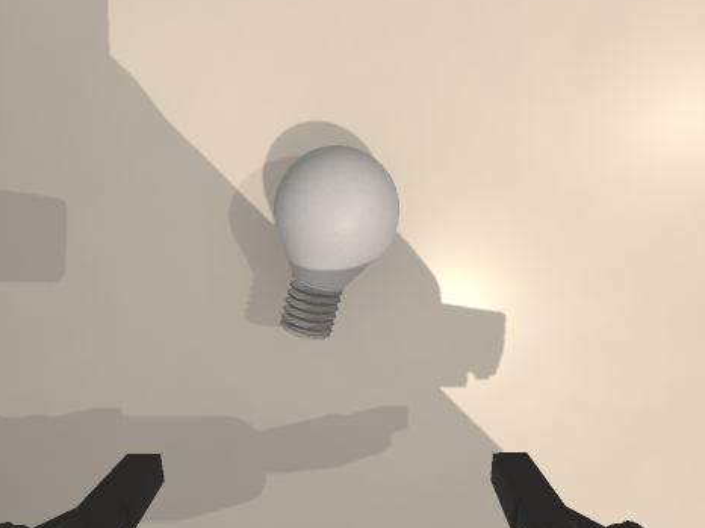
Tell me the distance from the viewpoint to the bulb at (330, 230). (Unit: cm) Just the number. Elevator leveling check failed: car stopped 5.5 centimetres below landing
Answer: 12.2
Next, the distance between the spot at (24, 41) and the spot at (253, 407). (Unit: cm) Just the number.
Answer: 14
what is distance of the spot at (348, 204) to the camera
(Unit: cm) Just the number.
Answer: 12.1
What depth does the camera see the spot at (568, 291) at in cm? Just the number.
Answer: 16.1
